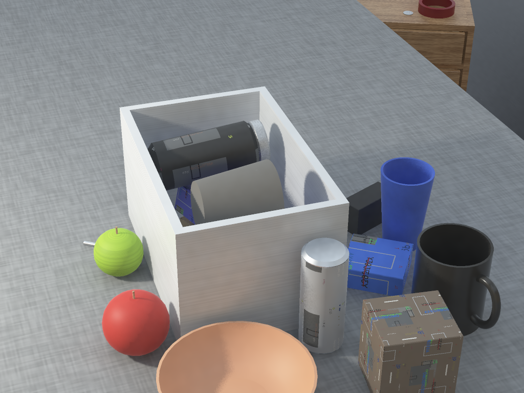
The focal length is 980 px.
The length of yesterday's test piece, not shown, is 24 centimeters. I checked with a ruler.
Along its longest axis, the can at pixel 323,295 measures 13.9 centimeters.
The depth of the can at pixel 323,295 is 108.6 centimeters.
